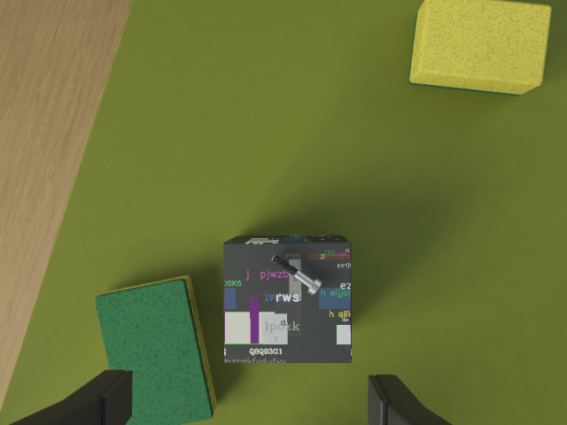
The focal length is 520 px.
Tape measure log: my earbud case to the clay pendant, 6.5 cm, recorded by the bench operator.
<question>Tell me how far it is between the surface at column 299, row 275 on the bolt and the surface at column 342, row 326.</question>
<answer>Around 4.5 cm.</answer>
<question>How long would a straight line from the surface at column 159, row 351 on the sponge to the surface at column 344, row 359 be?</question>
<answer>Around 14.7 cm.</answer>
